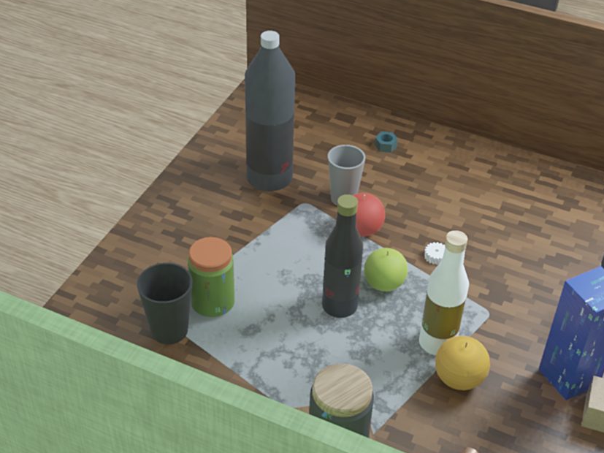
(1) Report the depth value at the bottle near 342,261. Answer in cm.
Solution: 153.5
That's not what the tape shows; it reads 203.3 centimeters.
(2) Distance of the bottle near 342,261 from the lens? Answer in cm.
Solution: 203.3
